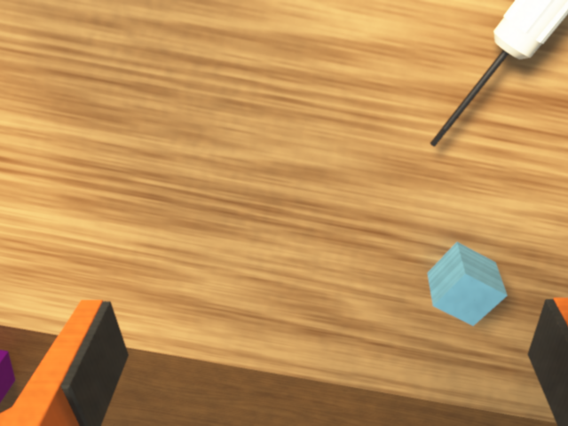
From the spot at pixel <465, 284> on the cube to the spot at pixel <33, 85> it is 10 inches.
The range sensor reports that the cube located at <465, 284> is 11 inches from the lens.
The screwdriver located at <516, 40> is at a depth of 8 inches.
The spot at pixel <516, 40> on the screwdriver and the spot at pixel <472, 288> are 5 inches apart.
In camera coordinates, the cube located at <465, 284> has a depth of 11 inches.
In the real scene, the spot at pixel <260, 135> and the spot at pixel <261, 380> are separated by 59 inches, point to point.
